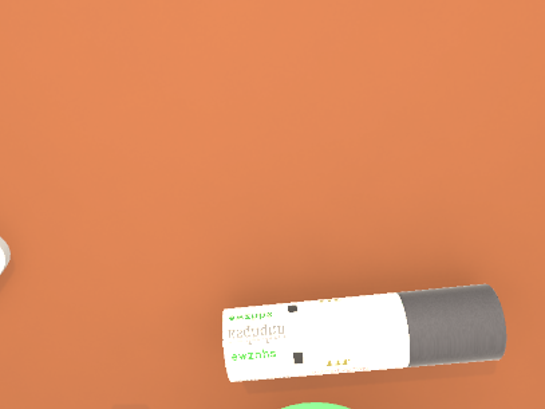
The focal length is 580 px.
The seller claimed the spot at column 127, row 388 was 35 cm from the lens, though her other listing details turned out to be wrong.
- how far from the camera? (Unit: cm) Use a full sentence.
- Seen from the camera, the spot at column 127, row 388 lies at a depth of 16 cm.
